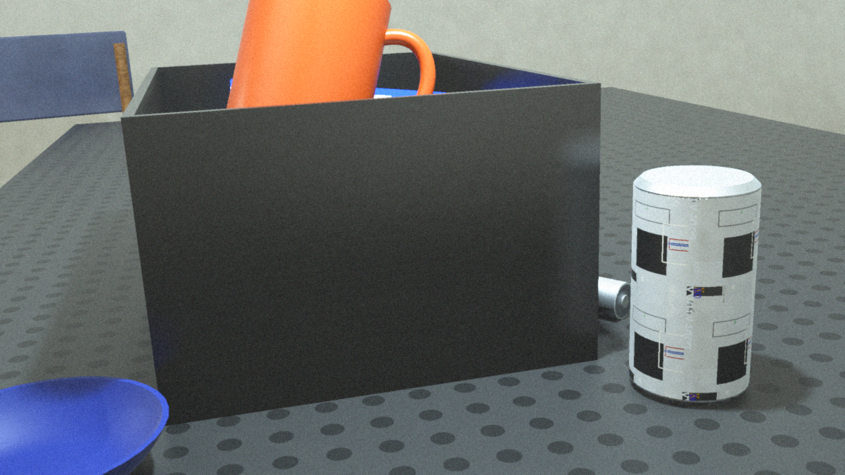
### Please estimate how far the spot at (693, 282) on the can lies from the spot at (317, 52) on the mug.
24.8 centimeters

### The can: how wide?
6.4 centimeters

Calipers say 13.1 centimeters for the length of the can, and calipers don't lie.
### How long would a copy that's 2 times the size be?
26.2 centimeters

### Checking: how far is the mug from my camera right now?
50.8 centimeters

